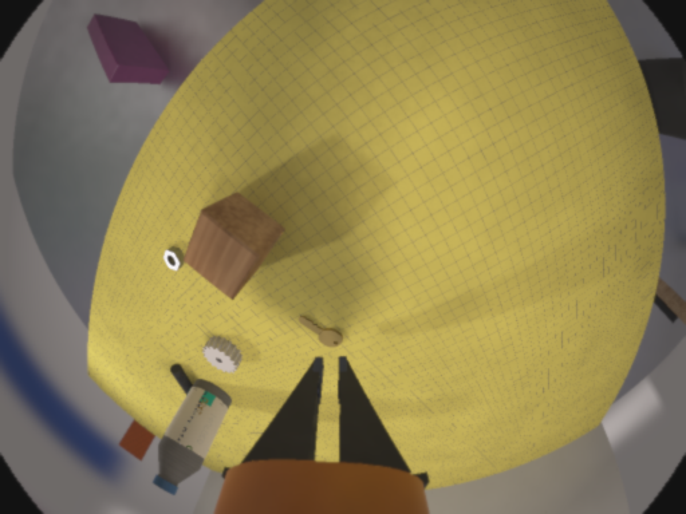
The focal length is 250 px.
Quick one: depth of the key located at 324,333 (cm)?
That's 17.7 cm.
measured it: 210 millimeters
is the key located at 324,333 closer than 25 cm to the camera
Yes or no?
Yes.
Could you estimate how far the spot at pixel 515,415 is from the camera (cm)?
The camera is 26.5 cm from the spot at pixel 515,415.
